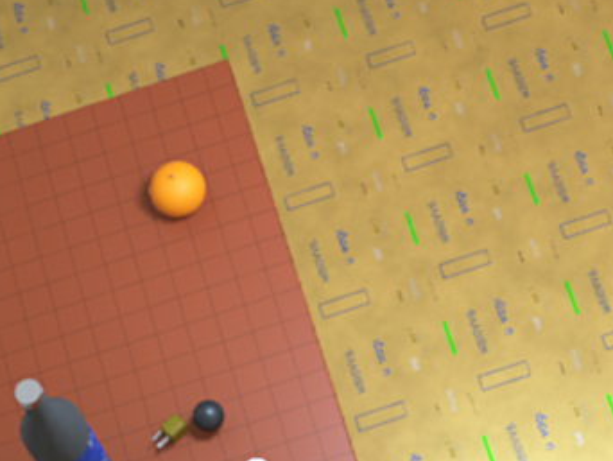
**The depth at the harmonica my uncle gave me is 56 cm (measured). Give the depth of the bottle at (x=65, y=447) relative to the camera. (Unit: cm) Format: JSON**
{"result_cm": 318}

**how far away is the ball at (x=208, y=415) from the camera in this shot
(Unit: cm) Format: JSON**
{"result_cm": 334}

